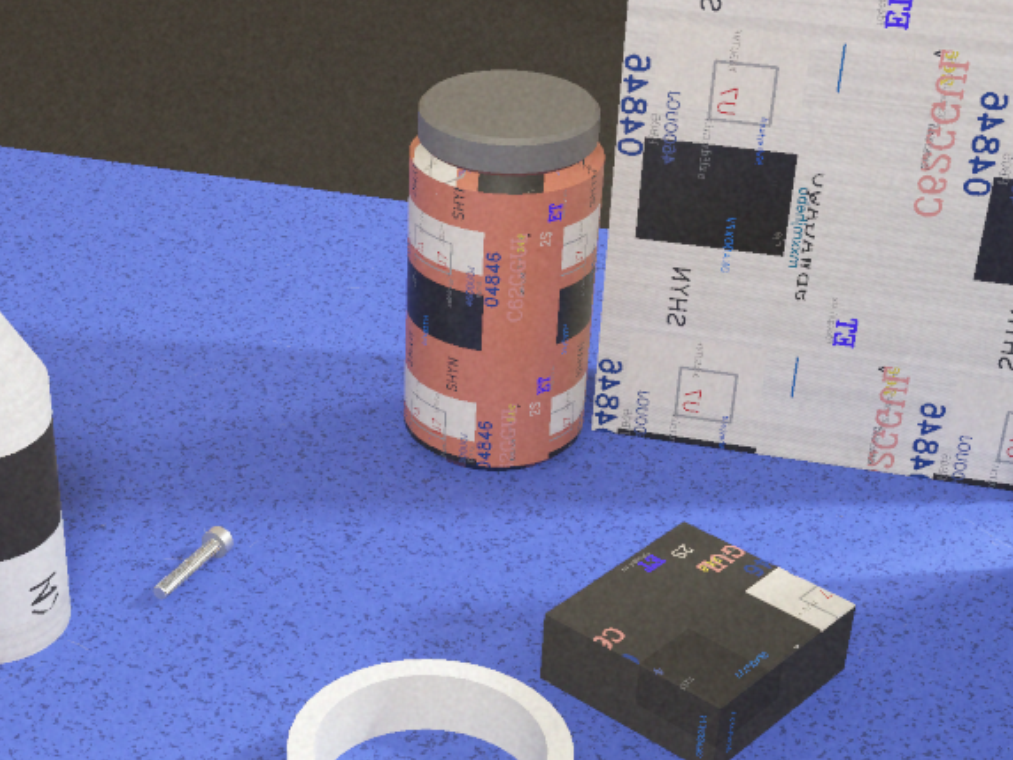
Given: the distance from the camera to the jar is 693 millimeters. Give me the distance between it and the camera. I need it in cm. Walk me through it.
Depth = 69.3 cm (your figure)
There's nothing to calculate: the depth is 69.3 cm.
